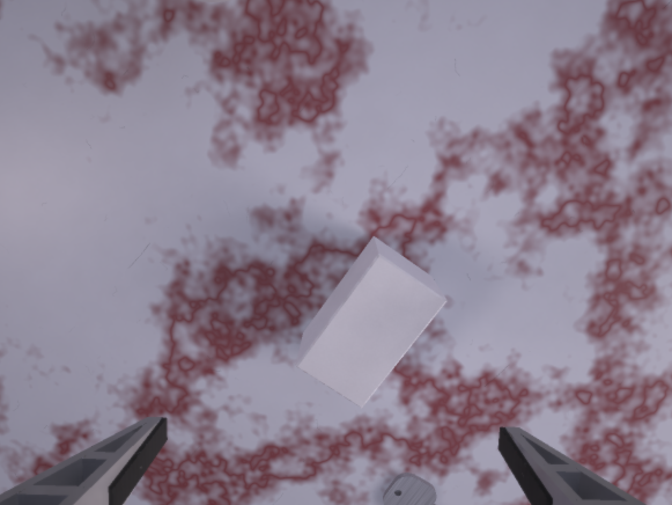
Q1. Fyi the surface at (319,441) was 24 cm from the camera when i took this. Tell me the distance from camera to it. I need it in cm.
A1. 24 cm

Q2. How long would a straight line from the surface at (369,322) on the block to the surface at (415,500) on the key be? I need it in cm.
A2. 12.8 cm

